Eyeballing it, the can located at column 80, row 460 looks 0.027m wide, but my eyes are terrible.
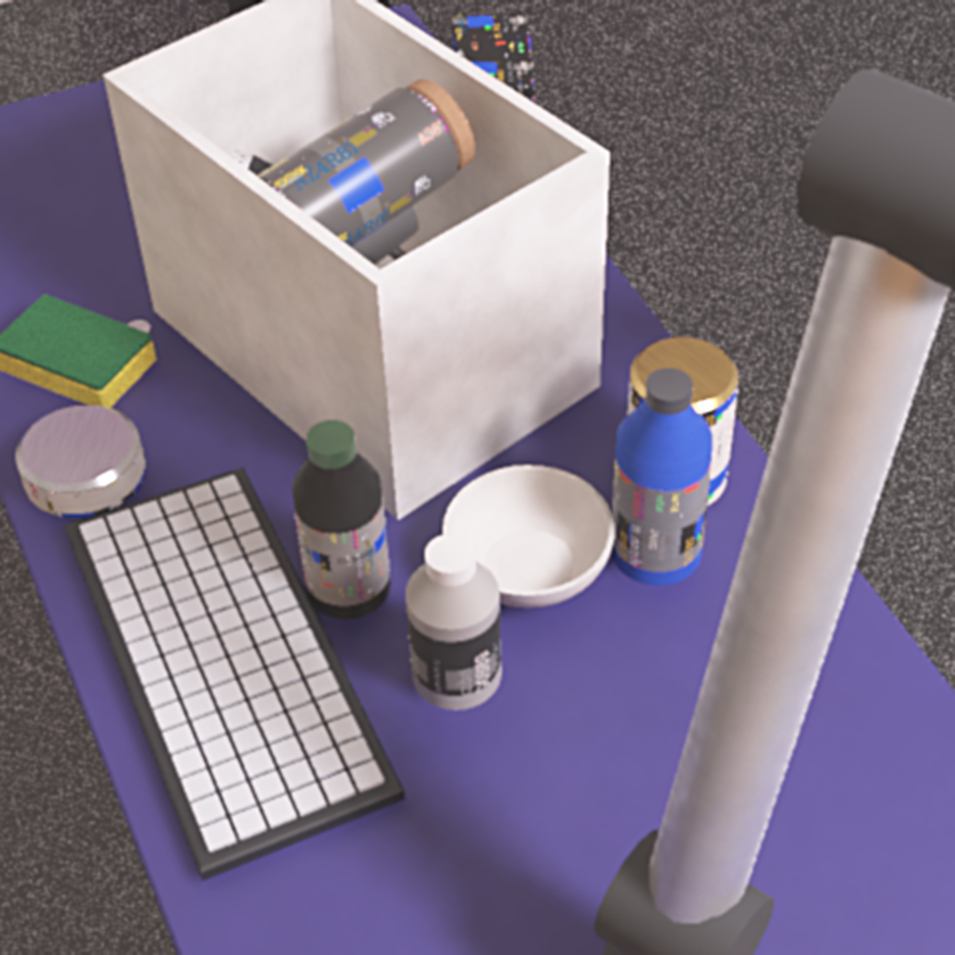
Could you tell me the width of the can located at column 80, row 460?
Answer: About 0.083m across.
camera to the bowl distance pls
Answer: 1.216m, roughly.
